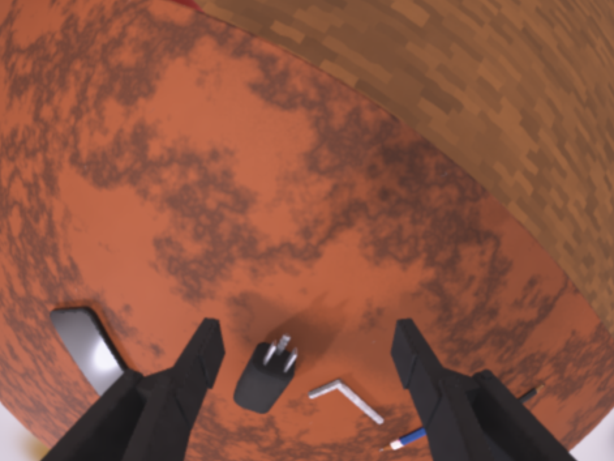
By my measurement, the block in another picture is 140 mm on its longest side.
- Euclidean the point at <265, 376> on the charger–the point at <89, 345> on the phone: 165 mm.
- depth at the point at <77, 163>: 138 mm.
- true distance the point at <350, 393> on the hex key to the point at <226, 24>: 245 mm.
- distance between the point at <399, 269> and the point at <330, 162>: 71 mm.
